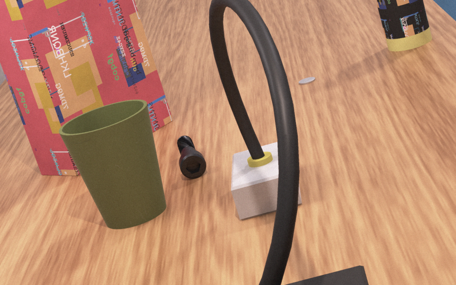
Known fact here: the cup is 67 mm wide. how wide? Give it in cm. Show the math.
Actual size = 6.7 cm, as given
Answer: 6.7 cm
